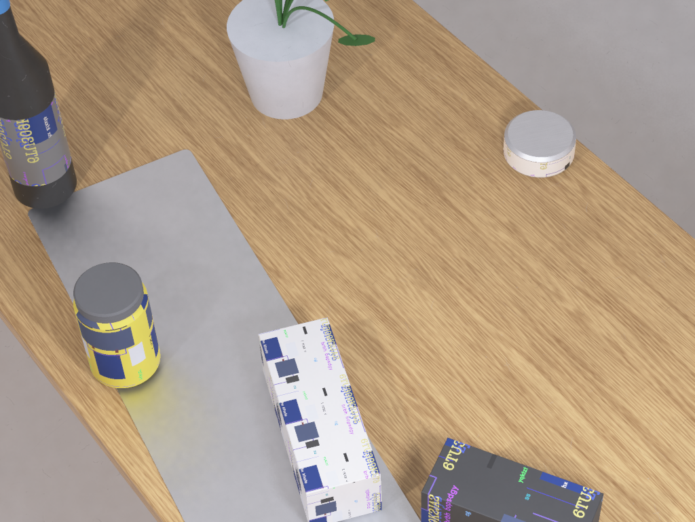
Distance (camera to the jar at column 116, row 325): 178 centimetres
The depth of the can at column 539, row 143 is 205 centimetres.
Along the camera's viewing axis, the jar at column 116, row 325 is 178 centimetres out.
